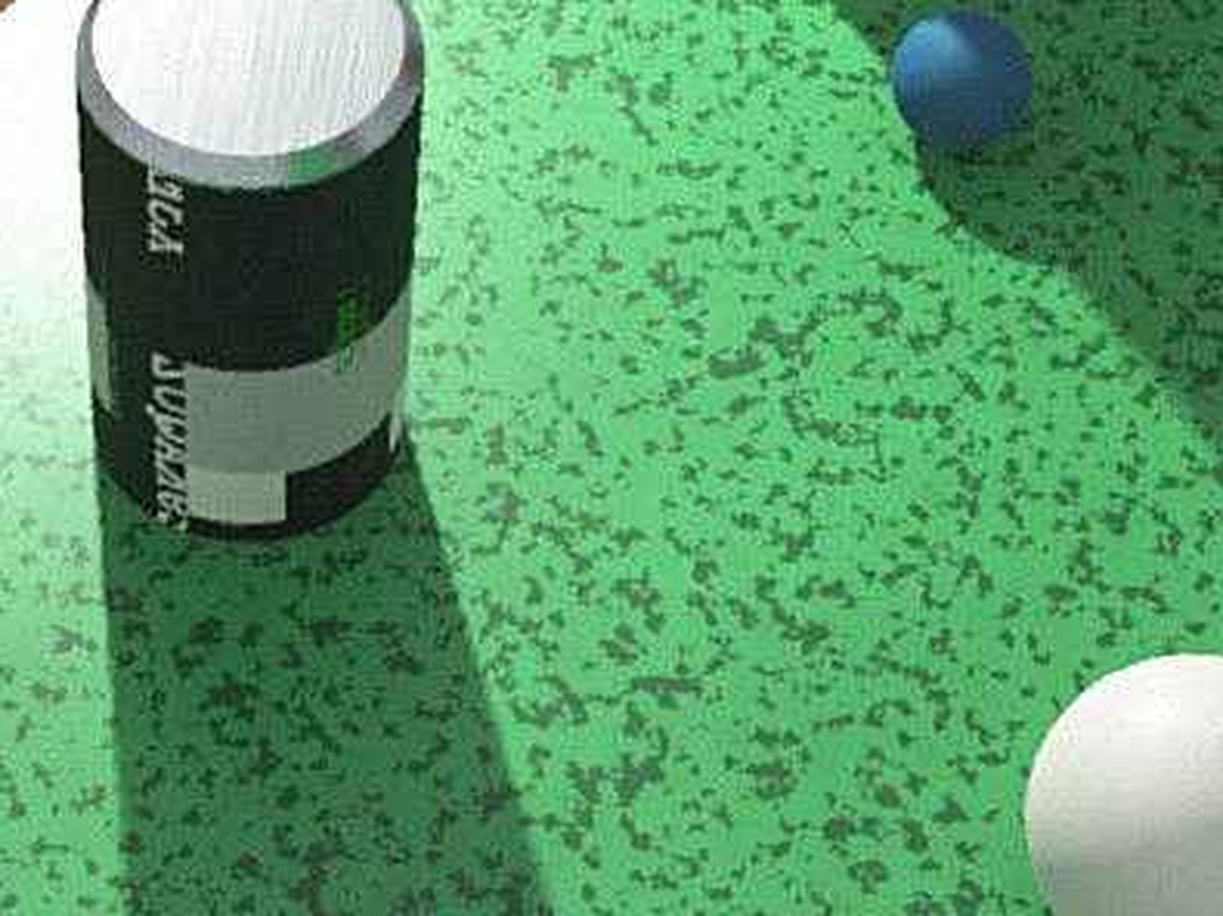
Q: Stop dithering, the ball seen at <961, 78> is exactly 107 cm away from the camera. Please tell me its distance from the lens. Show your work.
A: Depth = 107.0 cm (as stated)
No estimate is needed, so the answer is 107.0 cm.
